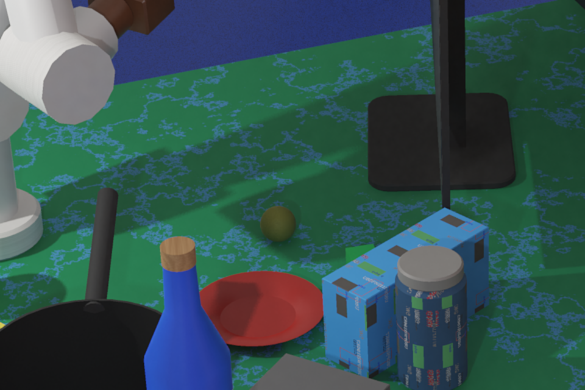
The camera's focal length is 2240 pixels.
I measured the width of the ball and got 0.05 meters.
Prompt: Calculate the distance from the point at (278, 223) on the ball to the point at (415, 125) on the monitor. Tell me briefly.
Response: Straight line: 0.39 meters.

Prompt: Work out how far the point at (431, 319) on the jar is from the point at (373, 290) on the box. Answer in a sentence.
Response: It comes to 0.1 meters.

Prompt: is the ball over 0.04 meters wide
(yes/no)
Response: Yes.

